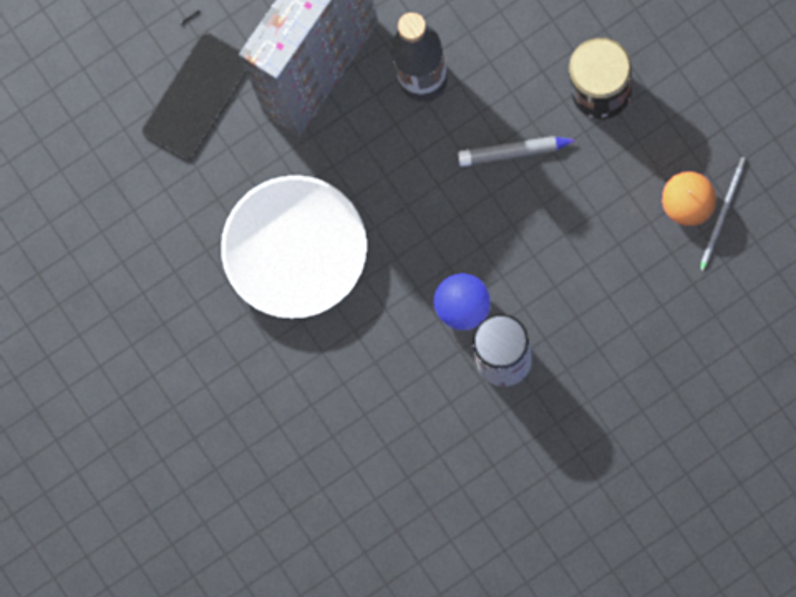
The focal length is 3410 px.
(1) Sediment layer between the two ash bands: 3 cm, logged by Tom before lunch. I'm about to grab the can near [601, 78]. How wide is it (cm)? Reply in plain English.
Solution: I'd say 7 cm.
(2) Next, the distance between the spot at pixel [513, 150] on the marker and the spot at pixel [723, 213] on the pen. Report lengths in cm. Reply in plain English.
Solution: That's roughly 27 cm.
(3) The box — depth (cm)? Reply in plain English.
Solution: It's 393 cm away.
